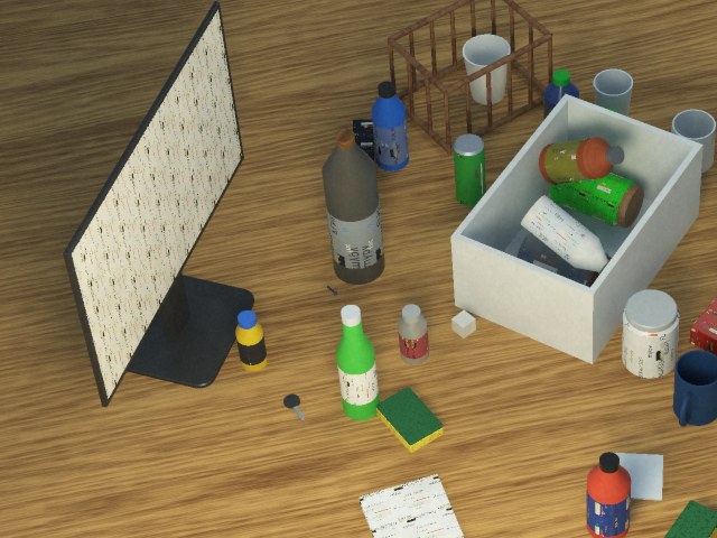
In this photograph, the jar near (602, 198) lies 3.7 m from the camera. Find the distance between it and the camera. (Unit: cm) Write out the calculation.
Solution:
Depth ~ 370.0 cm (your figure)
There's nothing to calculate: the depth is 370.0 cm.
